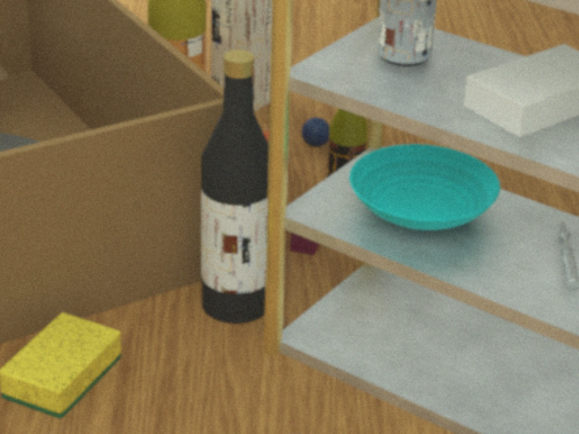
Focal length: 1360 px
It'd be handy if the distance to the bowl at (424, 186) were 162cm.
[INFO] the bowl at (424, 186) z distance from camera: 139cm
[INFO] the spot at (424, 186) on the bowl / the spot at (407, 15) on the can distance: 21cm
